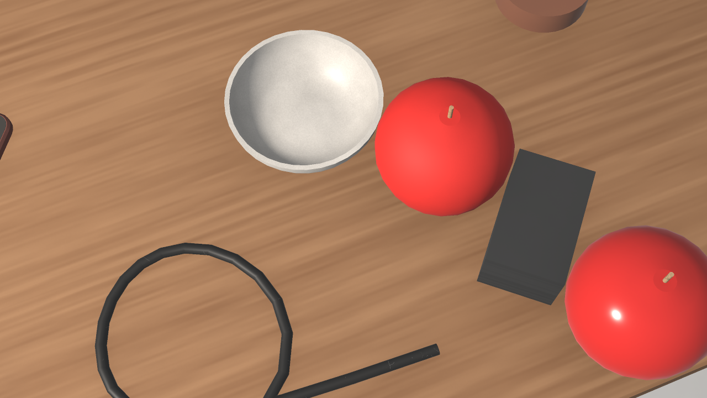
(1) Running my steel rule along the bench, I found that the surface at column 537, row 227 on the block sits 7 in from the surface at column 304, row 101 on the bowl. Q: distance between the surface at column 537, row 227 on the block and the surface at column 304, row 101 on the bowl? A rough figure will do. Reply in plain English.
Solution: In the real scene, the surface at column 537, row 227 on the block and the surface at column 304, row 101 on the bowl are separated by 7 in, point to point.
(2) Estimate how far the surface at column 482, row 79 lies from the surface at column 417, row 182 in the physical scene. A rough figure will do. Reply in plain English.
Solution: Straight-line distance, the surface at column 417, row 182 to the surface at column 482, row 79: 5 in.
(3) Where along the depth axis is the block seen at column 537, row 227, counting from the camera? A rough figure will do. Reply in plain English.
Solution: Seen from the camera, the block seen at column 537, row 227 lies at a depth of 20 in.
